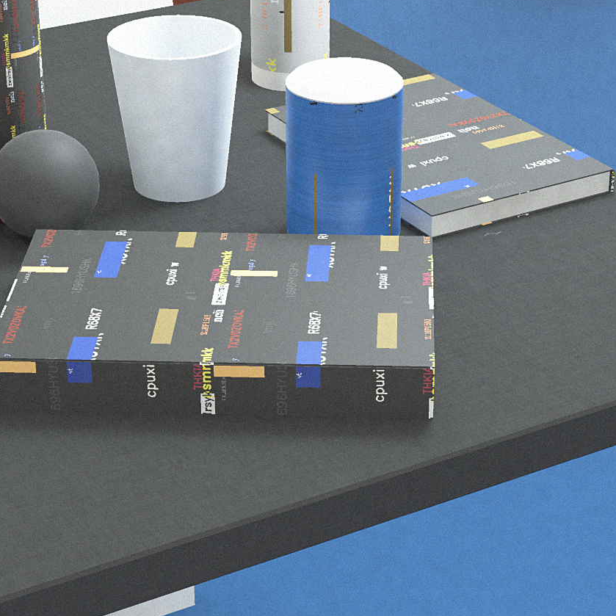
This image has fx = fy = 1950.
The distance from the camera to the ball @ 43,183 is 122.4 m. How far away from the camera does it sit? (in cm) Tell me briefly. About 122.4 centimeters, going by the photo. Is 122.4 m a typo?
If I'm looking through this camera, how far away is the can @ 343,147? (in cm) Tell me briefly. About 120.6 centimeters.
